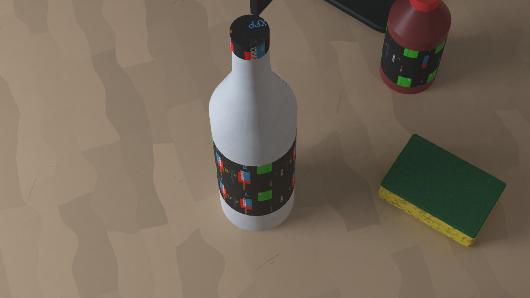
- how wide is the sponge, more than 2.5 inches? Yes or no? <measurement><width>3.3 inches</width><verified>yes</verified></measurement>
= Yes
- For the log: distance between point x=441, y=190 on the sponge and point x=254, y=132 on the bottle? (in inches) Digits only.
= 11
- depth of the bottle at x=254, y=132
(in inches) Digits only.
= 33.6
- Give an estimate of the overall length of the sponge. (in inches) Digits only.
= 4.7
